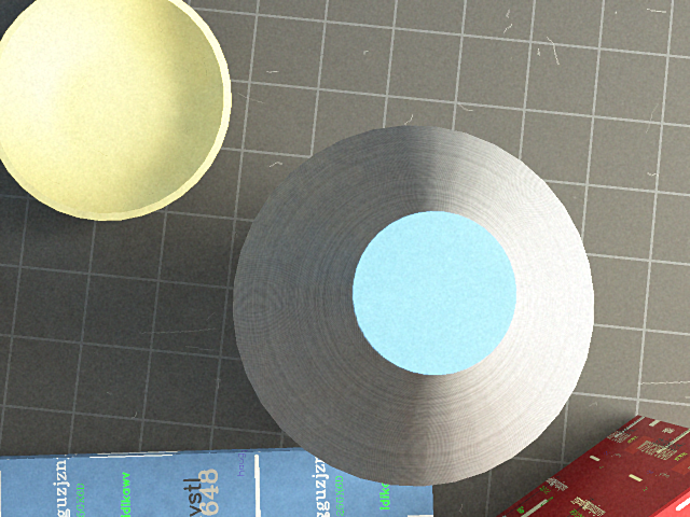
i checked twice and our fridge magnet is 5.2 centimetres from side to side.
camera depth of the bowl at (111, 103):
55 centimetres
